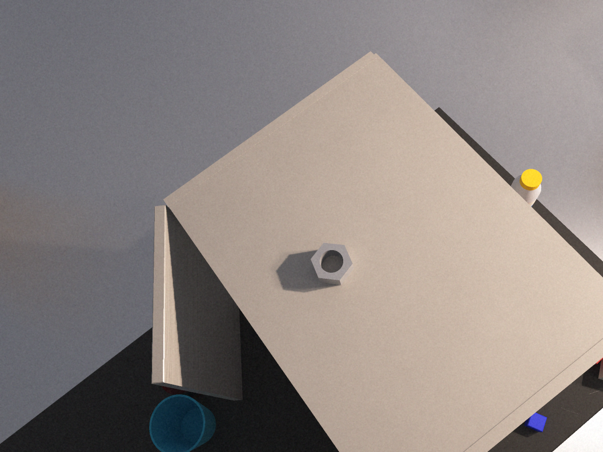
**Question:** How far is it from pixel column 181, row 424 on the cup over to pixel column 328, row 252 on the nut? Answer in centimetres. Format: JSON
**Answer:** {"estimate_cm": 48.3}

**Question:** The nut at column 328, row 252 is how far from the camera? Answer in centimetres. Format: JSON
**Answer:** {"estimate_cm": 60.4}

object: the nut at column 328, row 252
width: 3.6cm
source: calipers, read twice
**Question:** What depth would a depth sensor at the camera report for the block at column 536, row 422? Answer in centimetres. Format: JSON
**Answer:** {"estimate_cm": 78.1}

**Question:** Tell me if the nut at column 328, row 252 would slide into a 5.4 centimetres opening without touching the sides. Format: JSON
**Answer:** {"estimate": true}

